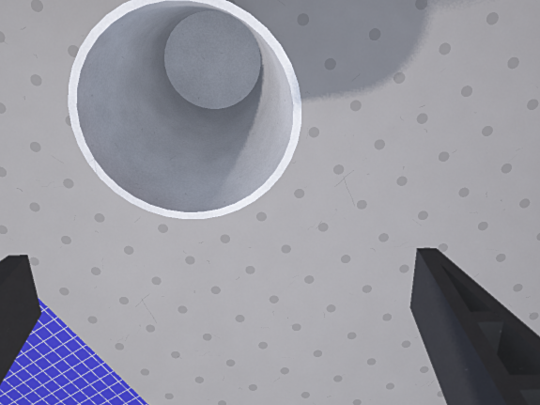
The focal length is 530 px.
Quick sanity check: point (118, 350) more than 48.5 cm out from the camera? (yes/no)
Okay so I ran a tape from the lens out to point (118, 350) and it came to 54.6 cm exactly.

Yes

